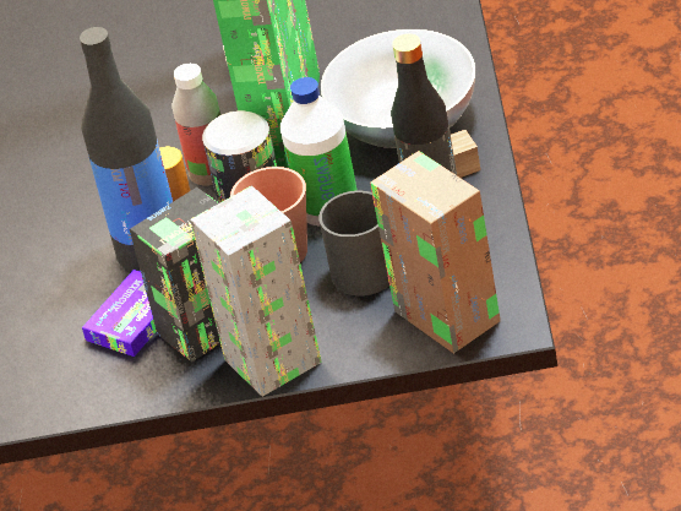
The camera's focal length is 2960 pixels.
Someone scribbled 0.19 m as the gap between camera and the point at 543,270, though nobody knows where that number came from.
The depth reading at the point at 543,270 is 4.19 m.
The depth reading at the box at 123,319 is 3.18 m.
